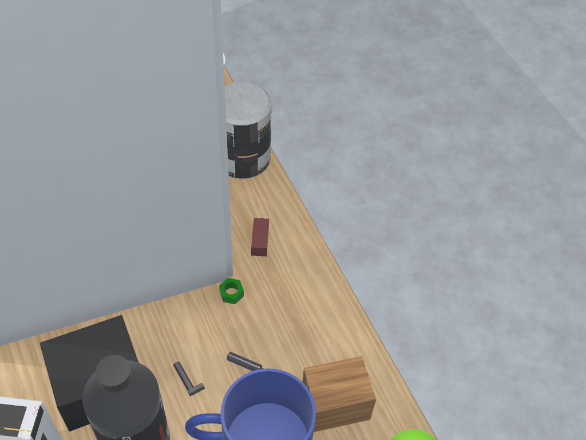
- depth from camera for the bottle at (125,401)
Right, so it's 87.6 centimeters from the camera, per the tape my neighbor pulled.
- 87.6 centimeters
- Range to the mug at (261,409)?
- 105.4 centimeters
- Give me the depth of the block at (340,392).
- 100.8 centimeters
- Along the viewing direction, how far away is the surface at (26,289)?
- 102.2 centimeters
